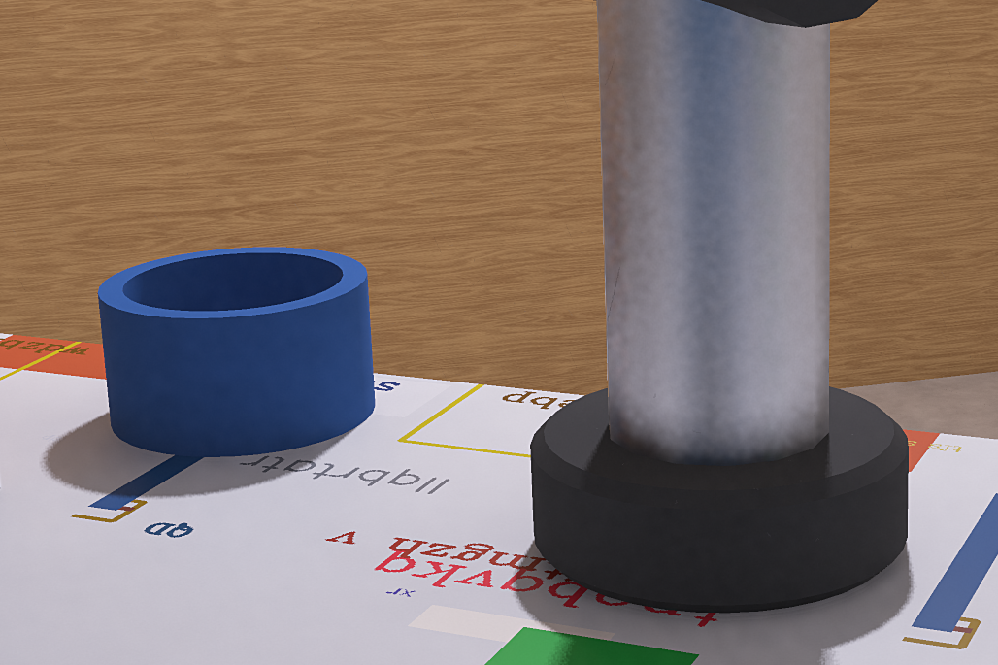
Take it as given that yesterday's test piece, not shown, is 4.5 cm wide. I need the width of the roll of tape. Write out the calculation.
Depth ≈ 71.4 cm
Edges: (105, 362), (371, 341)
Span in the image = √((371 − 105)² + (362 − 341)²) = 267 px
Focal length ≈ 2100 px
Real span = depth × span in the image / focal length = 71.4 × 267 / 2100 = 9.1 cm
